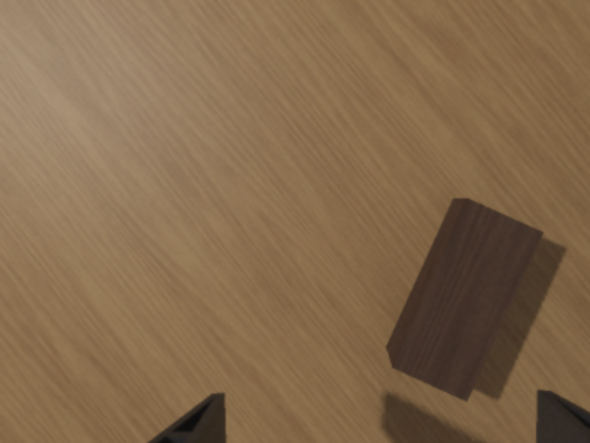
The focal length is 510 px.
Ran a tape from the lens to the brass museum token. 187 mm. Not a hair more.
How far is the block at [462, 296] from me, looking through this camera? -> 163 mm
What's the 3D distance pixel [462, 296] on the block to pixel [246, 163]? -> 90 mm
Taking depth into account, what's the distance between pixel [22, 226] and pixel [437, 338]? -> 156 mm
